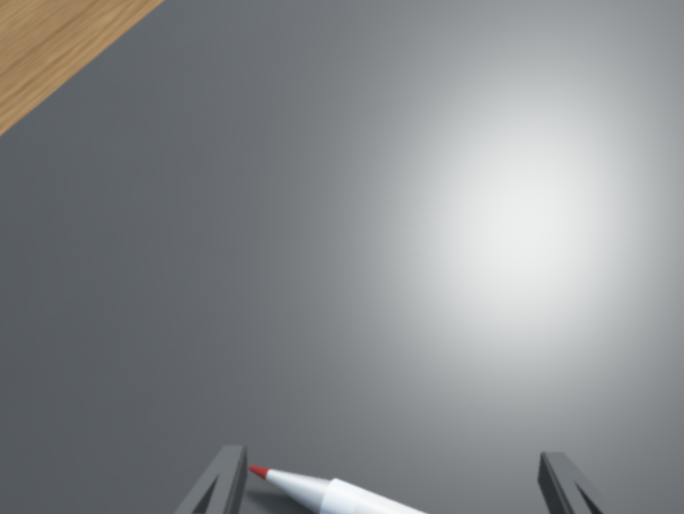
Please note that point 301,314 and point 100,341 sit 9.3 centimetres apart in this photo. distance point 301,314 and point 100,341 The 3D distance between point 301,314 and point 100,341 comes to 9.3 centimetres.
